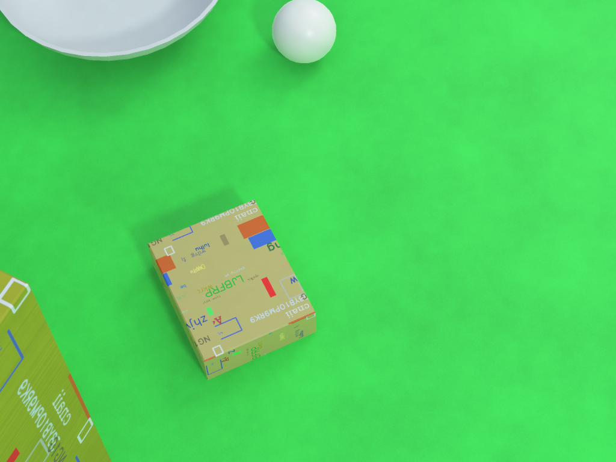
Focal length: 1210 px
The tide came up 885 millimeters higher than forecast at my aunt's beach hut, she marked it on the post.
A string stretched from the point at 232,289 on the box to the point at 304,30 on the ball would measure 187 millimeters.
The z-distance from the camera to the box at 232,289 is 707 millimeters.
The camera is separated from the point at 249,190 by 773 millimeters.
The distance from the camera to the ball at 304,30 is 788 millimeters.
